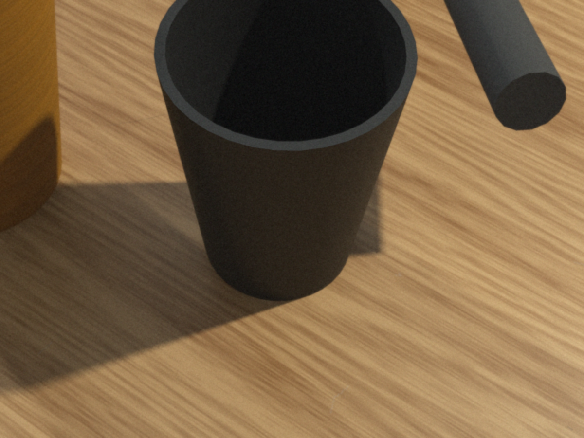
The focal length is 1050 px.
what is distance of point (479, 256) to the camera 35.8 cm
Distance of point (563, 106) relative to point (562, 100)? 8.9 cm
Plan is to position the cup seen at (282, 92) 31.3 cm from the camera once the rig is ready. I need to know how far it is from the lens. 33.9 cm
